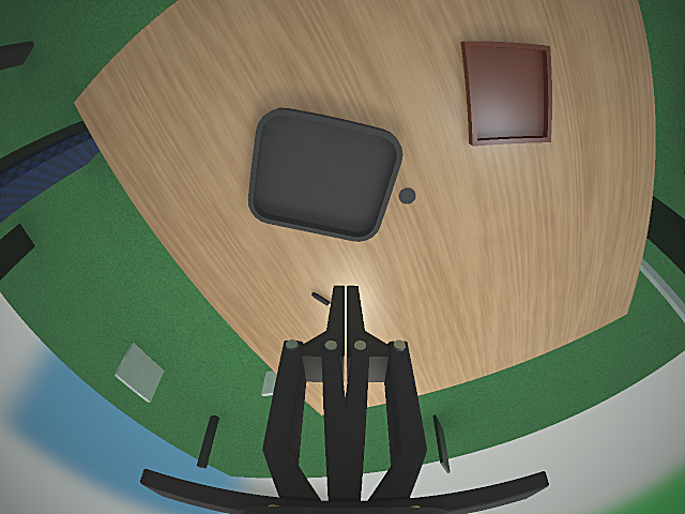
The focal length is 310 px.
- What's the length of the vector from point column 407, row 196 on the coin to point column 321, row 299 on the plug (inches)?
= 9.3
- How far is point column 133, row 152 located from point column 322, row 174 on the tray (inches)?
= 12.4
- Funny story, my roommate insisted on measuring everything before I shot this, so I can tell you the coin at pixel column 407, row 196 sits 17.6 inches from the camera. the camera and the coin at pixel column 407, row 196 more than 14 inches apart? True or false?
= True.
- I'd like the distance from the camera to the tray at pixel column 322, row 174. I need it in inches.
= 16.9
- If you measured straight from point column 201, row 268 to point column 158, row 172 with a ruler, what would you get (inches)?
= 7.7
